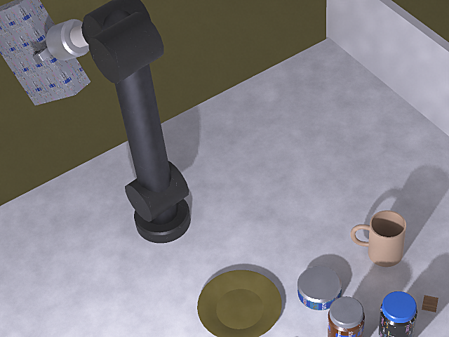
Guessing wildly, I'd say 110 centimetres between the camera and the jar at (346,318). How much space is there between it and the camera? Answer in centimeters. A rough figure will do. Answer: In camera coordinates, the jar at (346,318) has a depth of 161 centimetres.
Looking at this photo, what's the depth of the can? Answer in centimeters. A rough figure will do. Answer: The camera sees the can at a depth of 174 centimetres.
